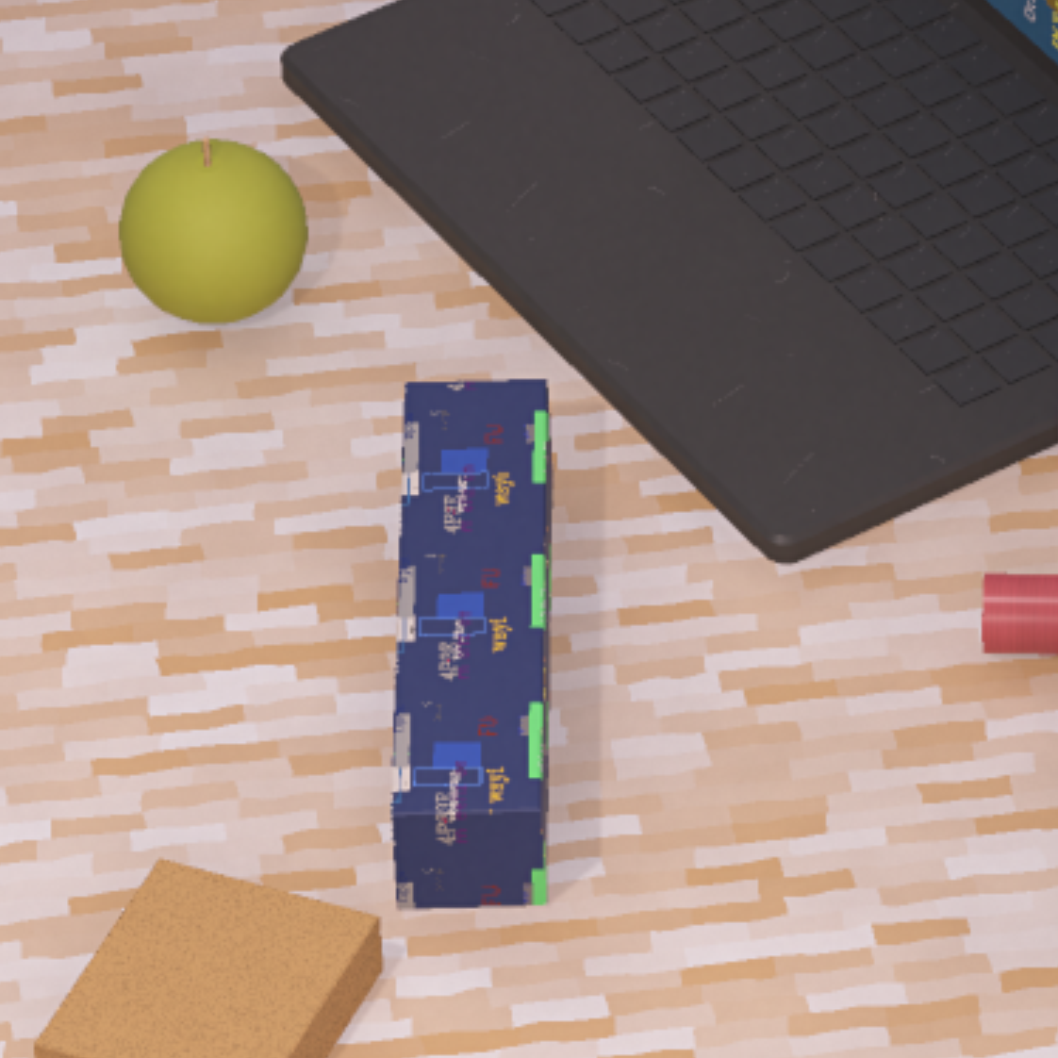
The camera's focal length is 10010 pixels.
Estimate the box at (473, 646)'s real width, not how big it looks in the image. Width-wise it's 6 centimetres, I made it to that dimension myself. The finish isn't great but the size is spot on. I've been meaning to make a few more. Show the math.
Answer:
Physical size ~ 6.0 cm (your figure)
So the width is 6.0 cm.
